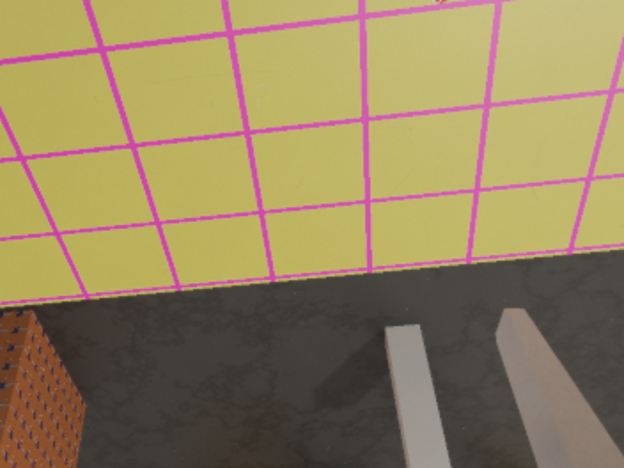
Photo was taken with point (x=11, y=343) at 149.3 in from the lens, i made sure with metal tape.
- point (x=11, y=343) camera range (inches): 149.3
